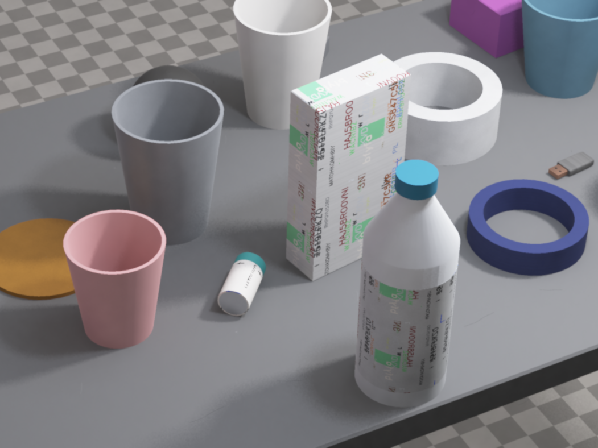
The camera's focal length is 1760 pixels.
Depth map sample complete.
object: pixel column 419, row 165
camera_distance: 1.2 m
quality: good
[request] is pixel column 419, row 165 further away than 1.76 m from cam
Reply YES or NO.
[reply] NO
